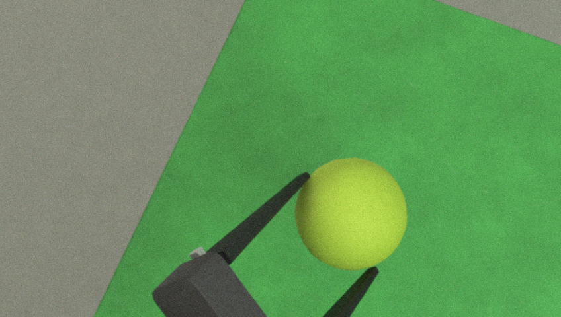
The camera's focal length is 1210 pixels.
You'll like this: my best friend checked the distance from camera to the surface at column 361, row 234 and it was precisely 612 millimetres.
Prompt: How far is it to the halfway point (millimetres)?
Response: 306 millimetres

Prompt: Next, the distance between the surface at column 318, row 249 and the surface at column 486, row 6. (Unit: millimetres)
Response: About 933 millimetres

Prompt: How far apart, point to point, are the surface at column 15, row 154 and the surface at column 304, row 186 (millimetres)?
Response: About 856 millimetres

